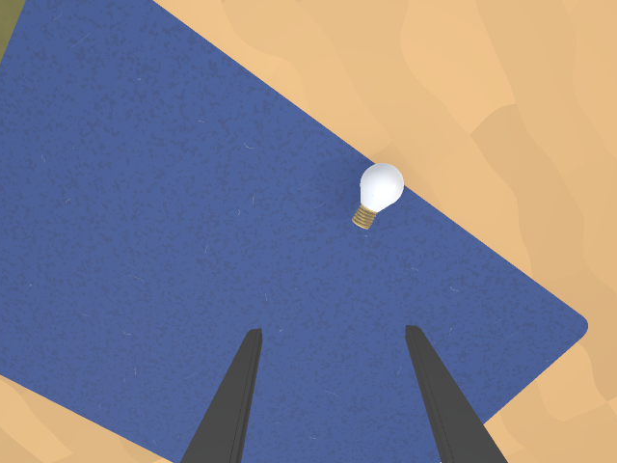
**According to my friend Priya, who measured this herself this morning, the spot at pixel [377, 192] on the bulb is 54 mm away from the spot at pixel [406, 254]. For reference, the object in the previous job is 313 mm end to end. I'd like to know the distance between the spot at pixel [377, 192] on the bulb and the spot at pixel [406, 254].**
I'll go with the given 54 mm.

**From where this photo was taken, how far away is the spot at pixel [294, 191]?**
The camera is 241 mm from the spot at pixel [294, 191].

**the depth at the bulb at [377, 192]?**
That's 217 mm.

